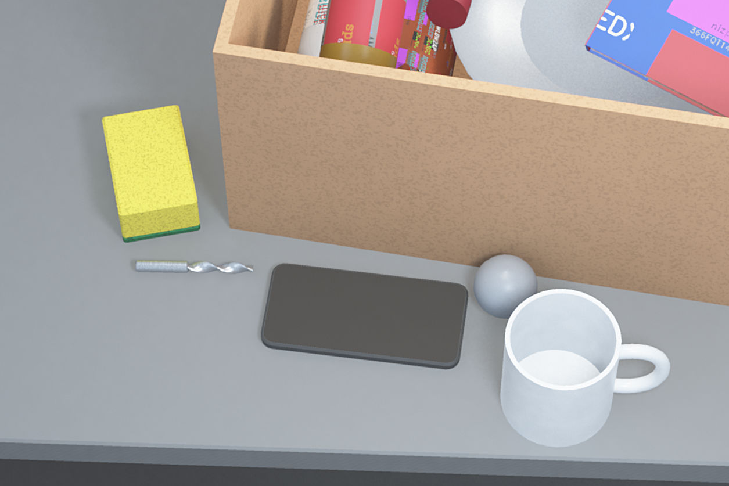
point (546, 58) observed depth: 185 cm
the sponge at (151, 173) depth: 183 cm
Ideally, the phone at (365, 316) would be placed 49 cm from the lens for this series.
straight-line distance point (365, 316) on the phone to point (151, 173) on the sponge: 19 cm
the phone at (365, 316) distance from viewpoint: 180 cm
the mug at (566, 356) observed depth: 179 cm
